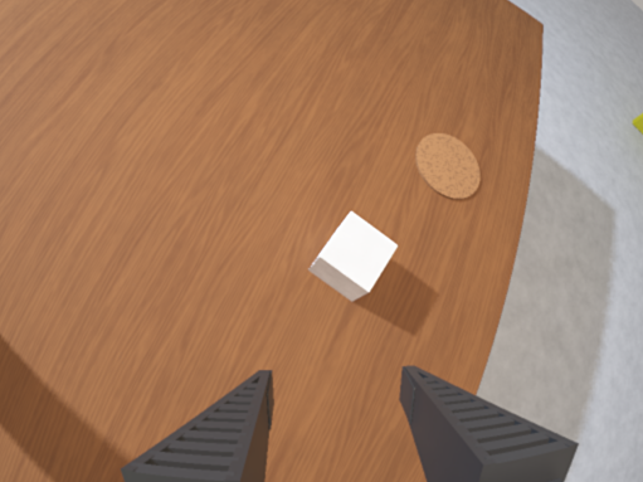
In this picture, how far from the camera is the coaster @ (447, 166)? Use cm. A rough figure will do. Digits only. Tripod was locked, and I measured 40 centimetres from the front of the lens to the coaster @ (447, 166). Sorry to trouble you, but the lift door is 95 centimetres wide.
40

